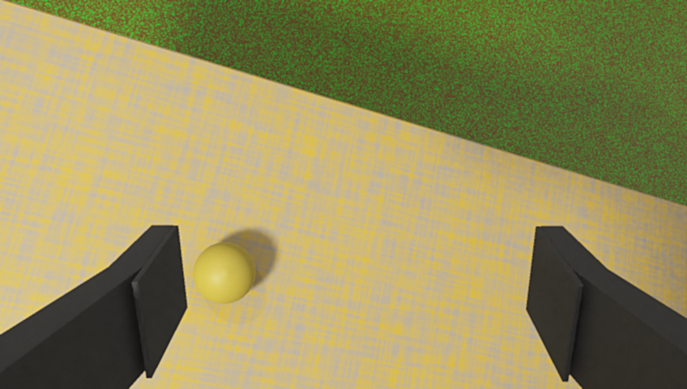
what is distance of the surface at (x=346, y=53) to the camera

Roughly 1.403 metres.

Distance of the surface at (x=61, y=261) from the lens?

Roughly 0.403 metres.

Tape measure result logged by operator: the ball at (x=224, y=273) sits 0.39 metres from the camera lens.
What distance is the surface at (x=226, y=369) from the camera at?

Roughly 0.421 metres.

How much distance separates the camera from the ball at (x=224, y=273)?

0.39 metres.

